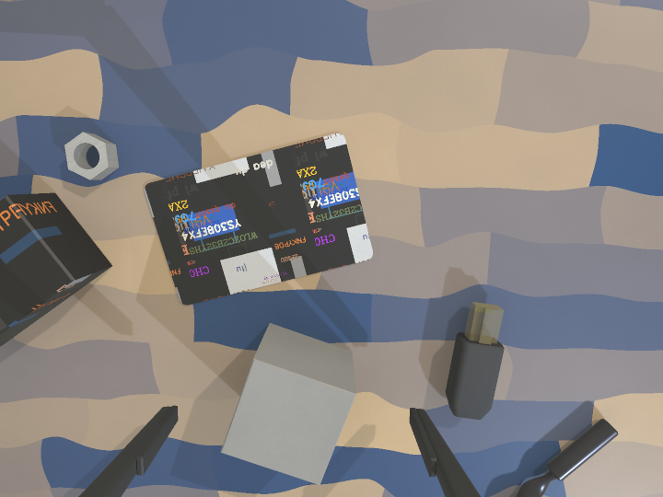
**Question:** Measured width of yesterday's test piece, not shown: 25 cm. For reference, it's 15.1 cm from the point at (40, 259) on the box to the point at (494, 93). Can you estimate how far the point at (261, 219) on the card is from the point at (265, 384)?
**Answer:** 5.5 cm

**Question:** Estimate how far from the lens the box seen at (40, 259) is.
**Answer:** 12.5 cm

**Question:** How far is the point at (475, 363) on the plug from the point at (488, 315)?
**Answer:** 1.7 cm

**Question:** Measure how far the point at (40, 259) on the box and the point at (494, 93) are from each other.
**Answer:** 15.1 cm

